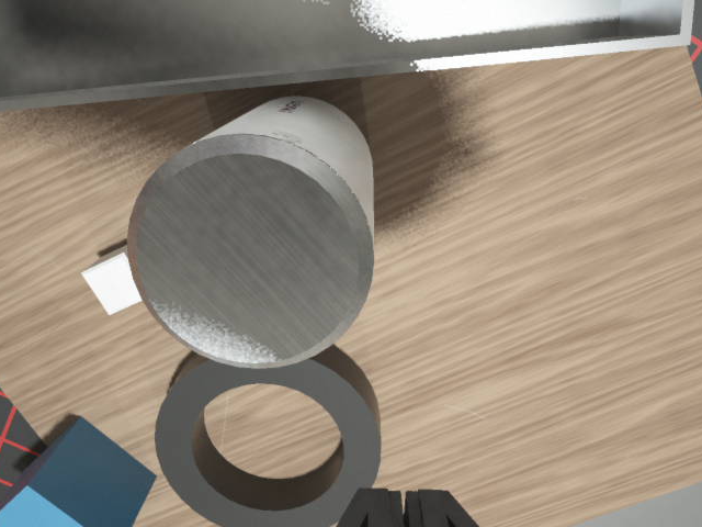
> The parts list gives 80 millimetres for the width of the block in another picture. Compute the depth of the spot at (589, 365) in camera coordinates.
Close to 298 millimetres.
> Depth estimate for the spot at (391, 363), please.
That's 301 millimetres.
